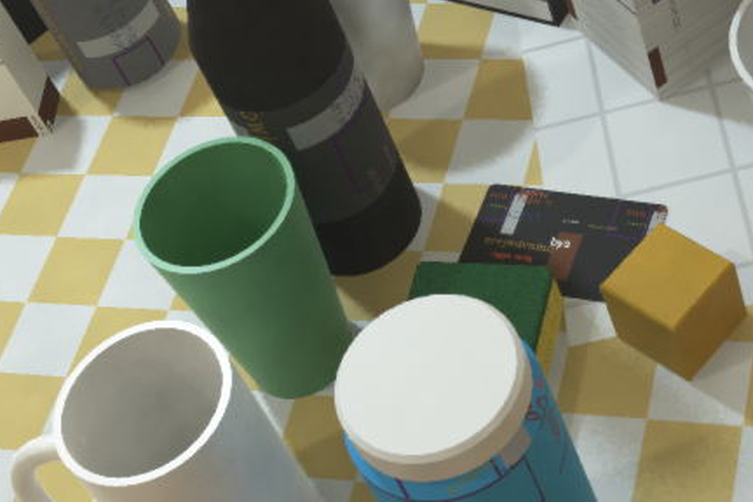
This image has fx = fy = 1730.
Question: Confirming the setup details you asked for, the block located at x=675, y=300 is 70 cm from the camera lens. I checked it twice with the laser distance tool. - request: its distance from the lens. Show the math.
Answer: Distance = 70.0 cm (your figure)
Answer: 70.0 cm
